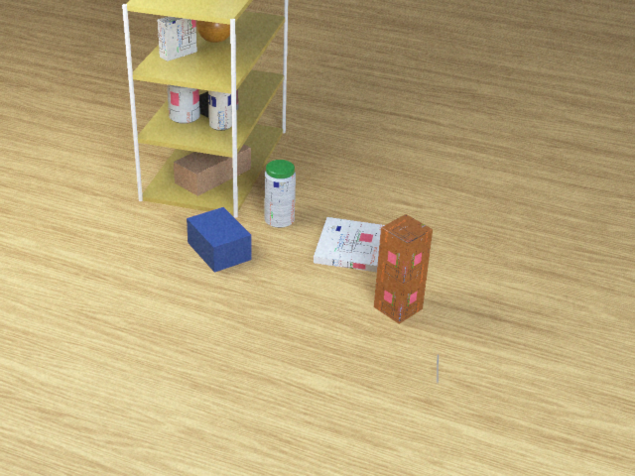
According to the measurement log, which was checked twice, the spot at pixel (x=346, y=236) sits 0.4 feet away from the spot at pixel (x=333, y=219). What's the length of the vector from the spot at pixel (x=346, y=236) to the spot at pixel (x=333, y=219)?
0.4 feet

